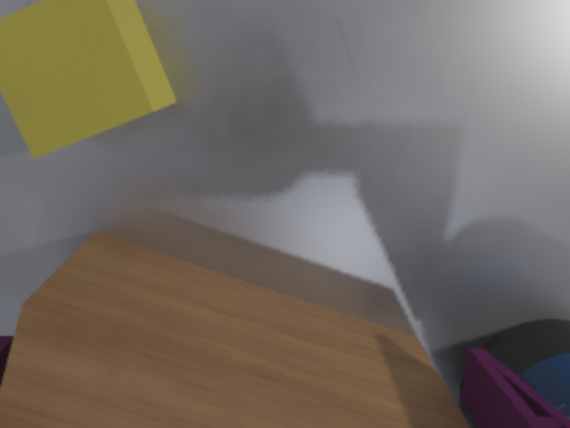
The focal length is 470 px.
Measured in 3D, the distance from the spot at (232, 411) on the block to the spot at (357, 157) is 6.5 centimeters.
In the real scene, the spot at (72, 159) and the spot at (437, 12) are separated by 9.7 centimeters, point to point.
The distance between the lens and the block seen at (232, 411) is 9.4 centimeters.
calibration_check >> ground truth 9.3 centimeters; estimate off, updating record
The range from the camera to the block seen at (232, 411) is 9.3 centimeters.
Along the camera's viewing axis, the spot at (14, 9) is 10.4 centimeters out.
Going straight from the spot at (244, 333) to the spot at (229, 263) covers 2.6 centimeters.
